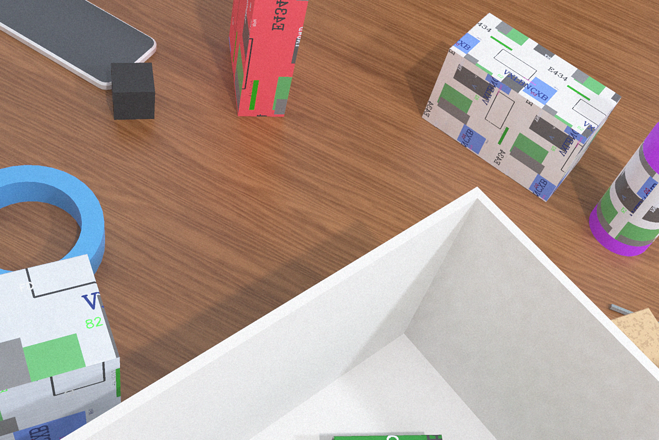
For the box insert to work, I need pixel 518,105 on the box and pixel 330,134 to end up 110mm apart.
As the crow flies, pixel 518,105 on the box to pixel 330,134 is 157mm.
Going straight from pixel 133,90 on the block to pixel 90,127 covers 48mm.
